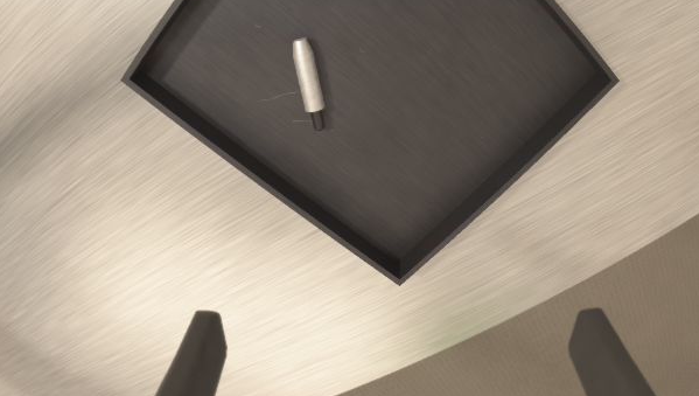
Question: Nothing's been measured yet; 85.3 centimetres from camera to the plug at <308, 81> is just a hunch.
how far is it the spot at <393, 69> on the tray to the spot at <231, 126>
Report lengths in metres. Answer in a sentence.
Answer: The Euclidean distance from the spot at <393, 69> on the tray to the spot at <231, 126> measures 0.085 metres.

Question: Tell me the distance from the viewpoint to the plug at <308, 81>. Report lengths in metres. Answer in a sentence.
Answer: The camera sees the plug at <308, 81> at a depth of 0.232 metres.

